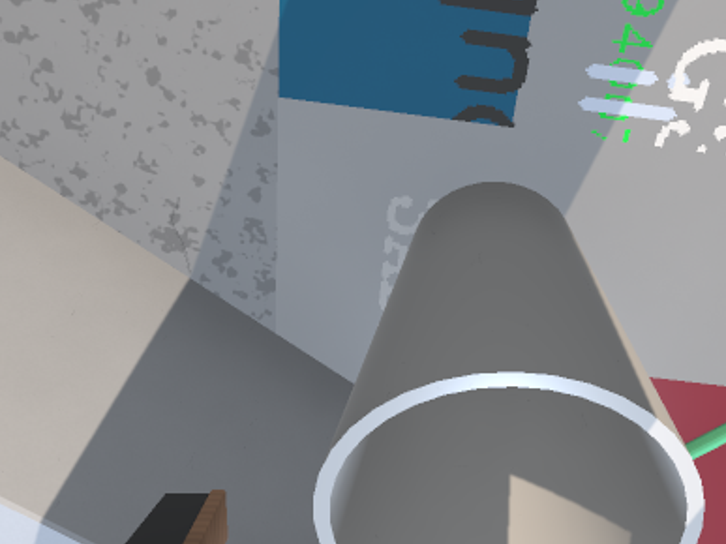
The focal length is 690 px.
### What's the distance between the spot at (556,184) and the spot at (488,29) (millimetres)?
~49 millimeters

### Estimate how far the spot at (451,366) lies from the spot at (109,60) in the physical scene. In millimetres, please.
~136 millimeters

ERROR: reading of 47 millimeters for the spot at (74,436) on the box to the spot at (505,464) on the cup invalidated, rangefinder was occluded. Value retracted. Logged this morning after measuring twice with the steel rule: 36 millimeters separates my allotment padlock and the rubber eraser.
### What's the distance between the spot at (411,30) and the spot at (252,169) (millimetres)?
~62 millimeters

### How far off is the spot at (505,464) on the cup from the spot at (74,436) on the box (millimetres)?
~102 millimeters

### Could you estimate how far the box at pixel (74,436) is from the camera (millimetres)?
~170 millimeters

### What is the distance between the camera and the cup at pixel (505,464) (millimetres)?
~175 millimeters

